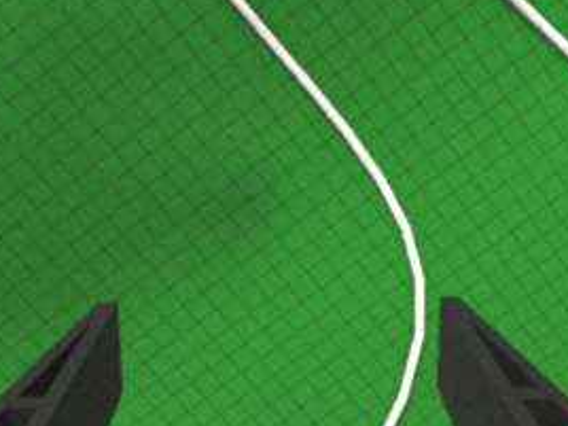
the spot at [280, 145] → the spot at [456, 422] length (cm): 13.1
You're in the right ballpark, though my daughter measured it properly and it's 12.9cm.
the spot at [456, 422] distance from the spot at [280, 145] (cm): 12.9
